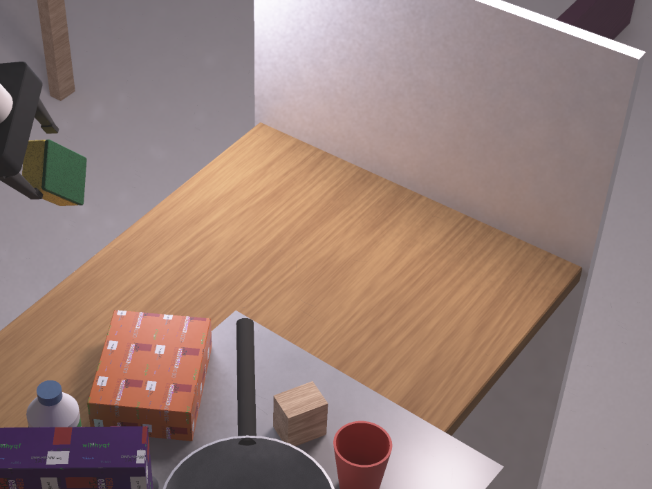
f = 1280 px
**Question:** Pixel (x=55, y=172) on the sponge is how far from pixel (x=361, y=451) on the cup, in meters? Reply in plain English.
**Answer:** I'd say 0.51 metres.

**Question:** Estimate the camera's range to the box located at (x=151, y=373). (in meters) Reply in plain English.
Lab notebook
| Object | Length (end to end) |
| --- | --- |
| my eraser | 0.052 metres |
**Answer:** I'd say 1.66 metres.

